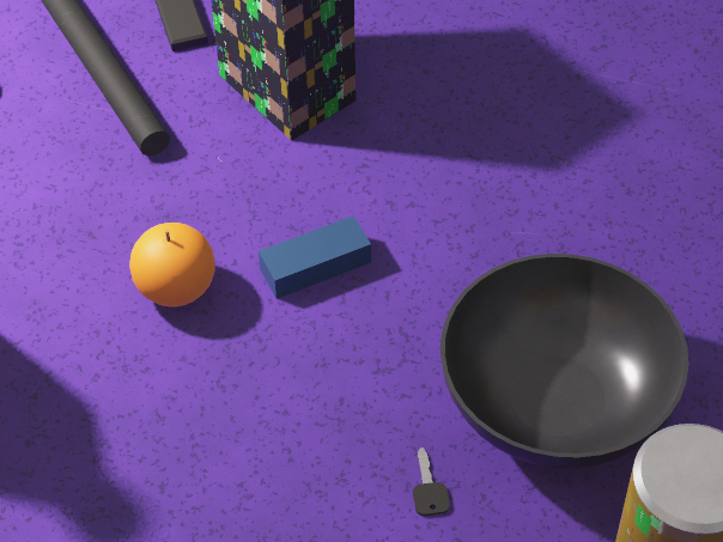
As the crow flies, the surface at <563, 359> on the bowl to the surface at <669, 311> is 0.085 metres.
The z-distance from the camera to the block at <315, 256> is 1.174 metres.
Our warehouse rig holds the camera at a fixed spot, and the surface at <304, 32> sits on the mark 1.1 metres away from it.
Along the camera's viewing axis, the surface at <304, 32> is 1.1 metres out.
